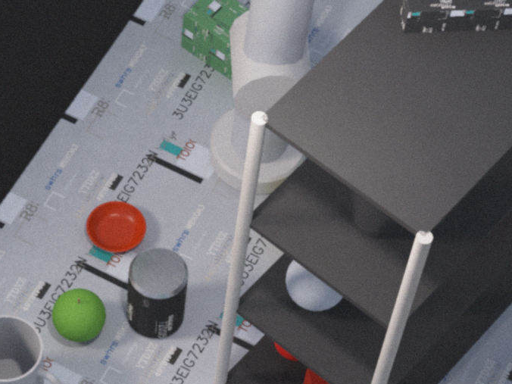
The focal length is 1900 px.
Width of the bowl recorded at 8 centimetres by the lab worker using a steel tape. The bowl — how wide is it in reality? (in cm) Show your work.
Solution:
Real span ≈ 8.0 cm (your figure)
Answer: 8.0 cm
